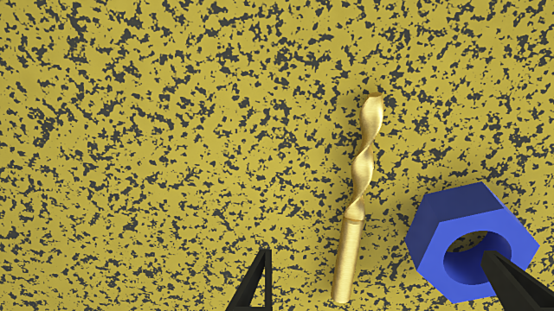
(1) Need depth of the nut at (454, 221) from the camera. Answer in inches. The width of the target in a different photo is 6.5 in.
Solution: Depth: 6.3 in.
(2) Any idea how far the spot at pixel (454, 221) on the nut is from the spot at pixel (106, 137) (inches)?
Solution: Around 5.2 in, point to point.
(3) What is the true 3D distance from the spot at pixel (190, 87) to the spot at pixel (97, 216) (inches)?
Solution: 2.7 in or so.
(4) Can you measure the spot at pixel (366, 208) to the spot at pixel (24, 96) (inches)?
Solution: Around 5.4 in, point to point.
